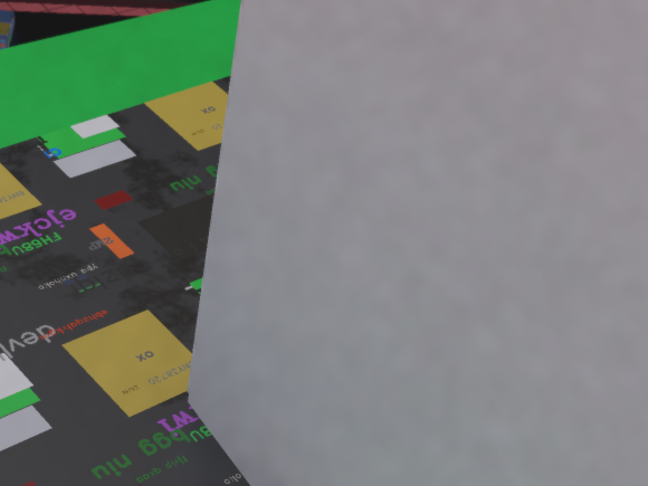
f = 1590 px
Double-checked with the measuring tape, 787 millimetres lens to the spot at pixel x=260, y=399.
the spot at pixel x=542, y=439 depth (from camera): 598 millimetres.
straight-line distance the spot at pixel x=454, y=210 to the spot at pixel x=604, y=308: 85 millimetres.
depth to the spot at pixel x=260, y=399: 787 millimetres.
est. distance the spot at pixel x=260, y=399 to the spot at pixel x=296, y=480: 44 millimetres.
